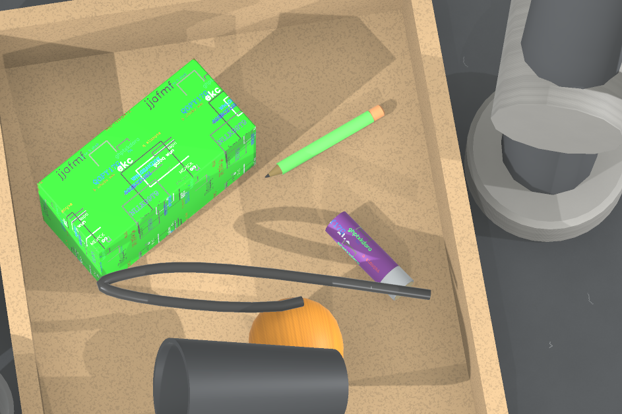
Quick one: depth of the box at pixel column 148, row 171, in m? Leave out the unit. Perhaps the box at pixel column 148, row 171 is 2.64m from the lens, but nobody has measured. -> 2.47
